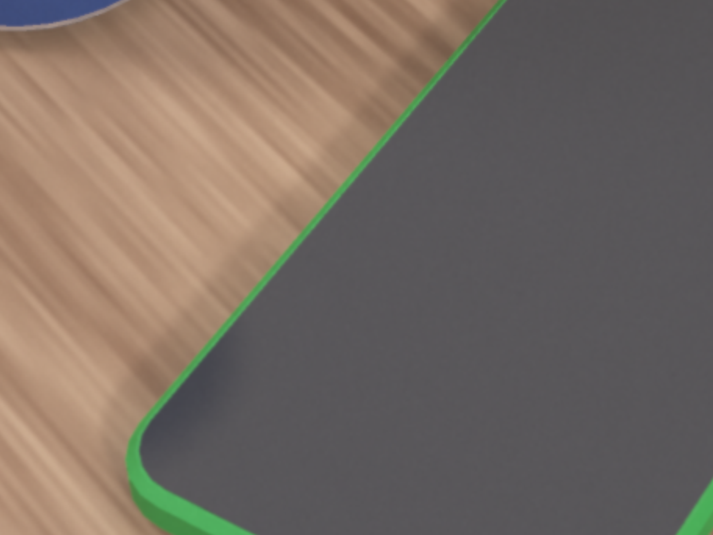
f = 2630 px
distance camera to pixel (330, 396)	36.8 cm
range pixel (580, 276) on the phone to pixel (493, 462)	3.6 cm
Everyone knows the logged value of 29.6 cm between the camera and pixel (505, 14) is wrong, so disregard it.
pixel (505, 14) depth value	41.8 cm
